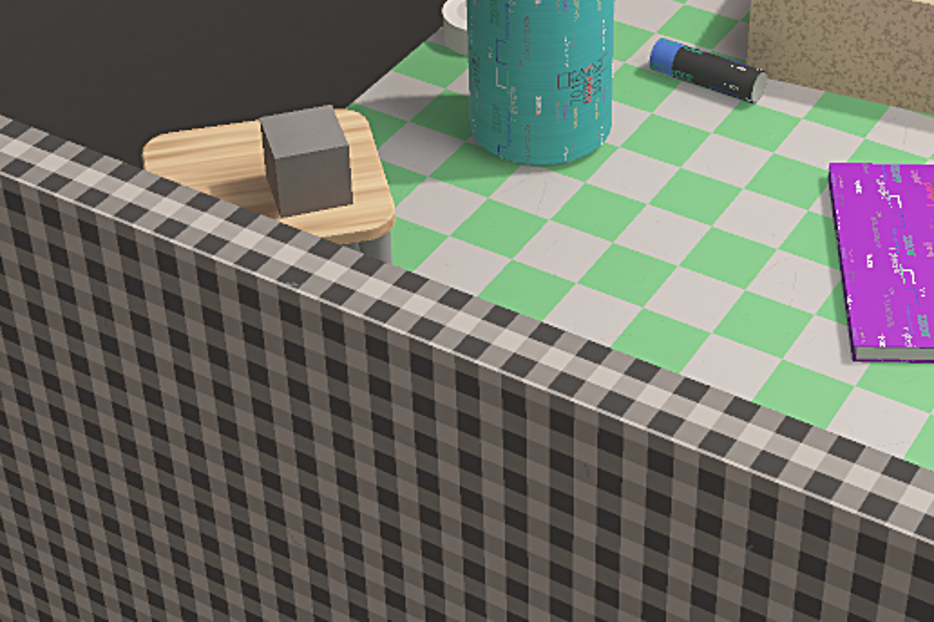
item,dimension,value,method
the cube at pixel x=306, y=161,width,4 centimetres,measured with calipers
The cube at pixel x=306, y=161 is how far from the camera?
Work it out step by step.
Physical size = 4.0 cm, as given
Edge pixels: (267, 168), (348, 153)
Apparent size = √((348 - 267)² + (168 - 153)²) = 82 px
Focal length ≈ 1970 px
Depth = focal length · physical size / apparent size = 1970 · 4.0 / 82 = 96.1 cm
